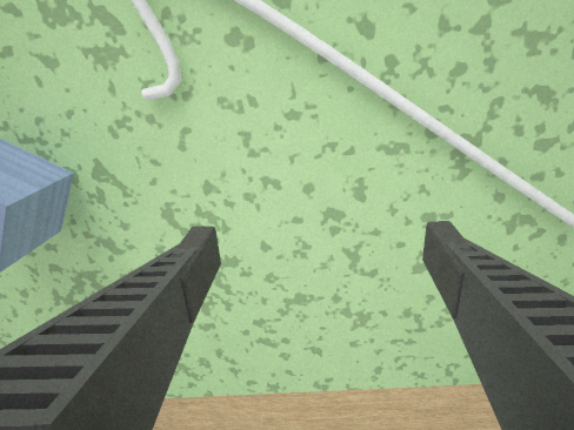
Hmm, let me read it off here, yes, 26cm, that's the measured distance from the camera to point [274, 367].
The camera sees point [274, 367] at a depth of 26cm.
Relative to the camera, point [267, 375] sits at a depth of 26.5cm.
